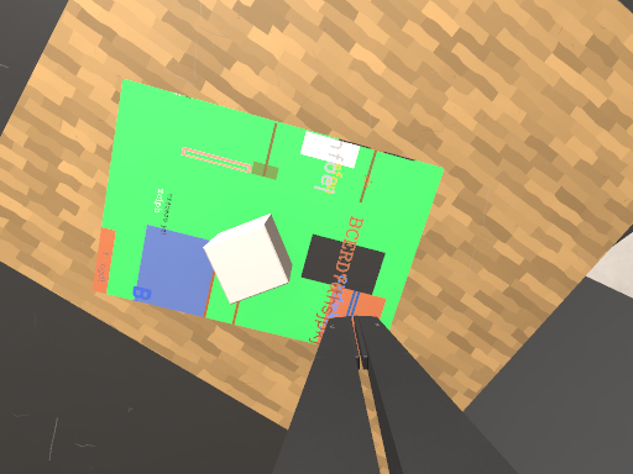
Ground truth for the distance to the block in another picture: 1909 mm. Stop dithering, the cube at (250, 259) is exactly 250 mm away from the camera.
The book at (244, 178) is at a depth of 281 mm.
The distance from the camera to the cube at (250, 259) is 250 mm.
